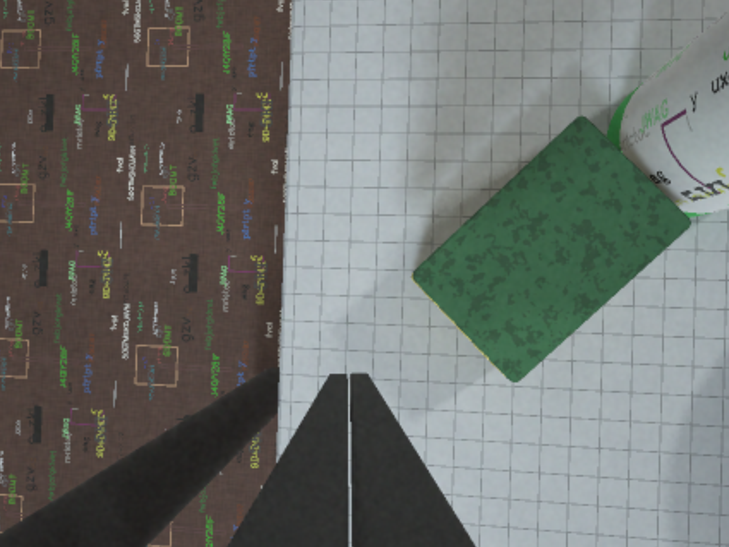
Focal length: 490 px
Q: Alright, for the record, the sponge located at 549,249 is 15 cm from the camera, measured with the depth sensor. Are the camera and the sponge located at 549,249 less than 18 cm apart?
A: Yes
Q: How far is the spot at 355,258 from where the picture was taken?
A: 19 cm
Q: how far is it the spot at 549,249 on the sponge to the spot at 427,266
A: 4 cm
